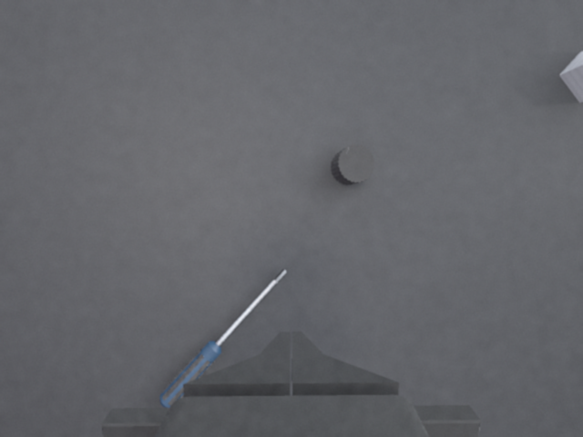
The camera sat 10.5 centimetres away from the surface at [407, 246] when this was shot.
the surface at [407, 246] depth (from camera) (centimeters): 10.5
